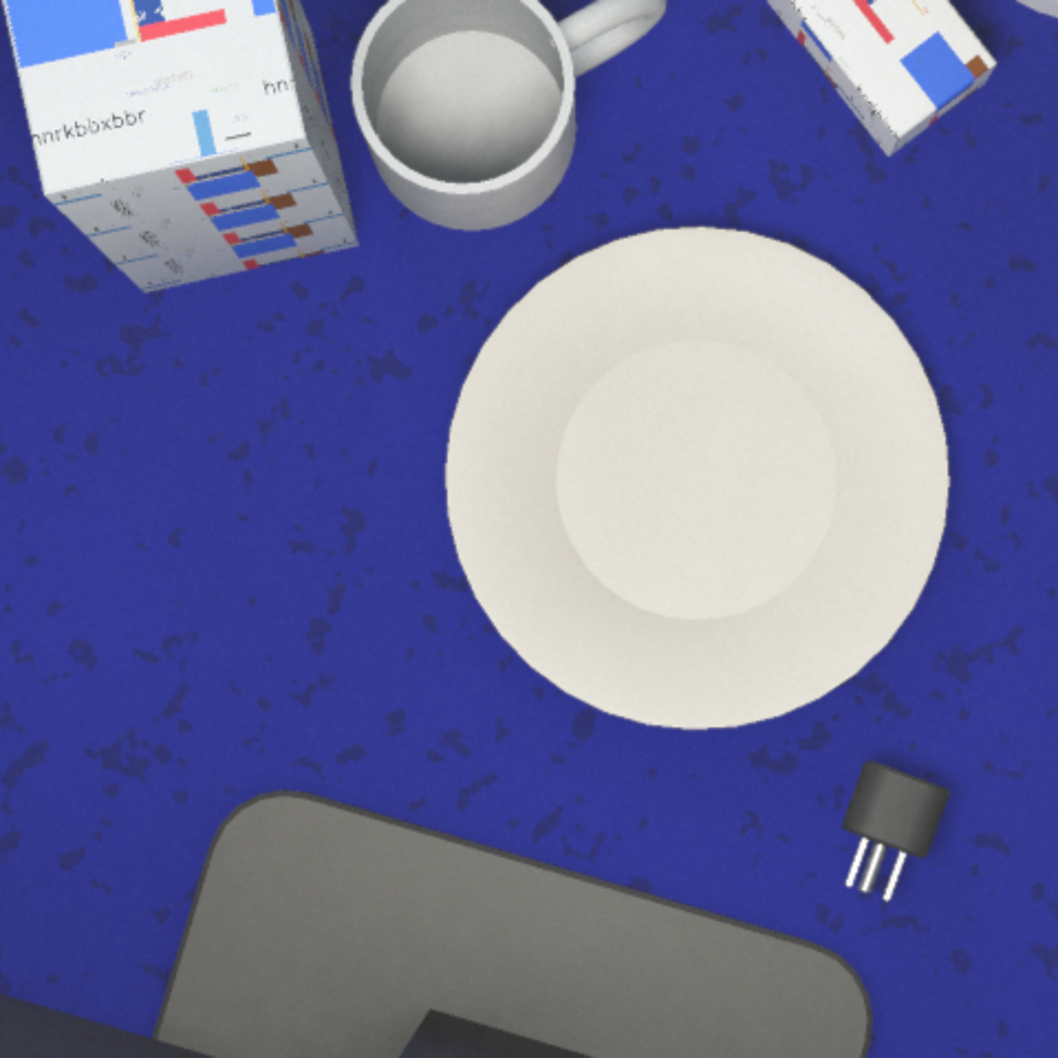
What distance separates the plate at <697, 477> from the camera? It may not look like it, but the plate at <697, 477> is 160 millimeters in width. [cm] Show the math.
Real size = 16.0 cm, as given
Edge pixels: (473, 366), (920, 589)
Size in the image = sqrt((920 - 473)**2 + (589 - 366)**2) = 500 px
Focal length ~ 3770 px
Distance from the camera = focal length * real size / size in the image = 3770 * 16.0 / 500 = 120.6 cm
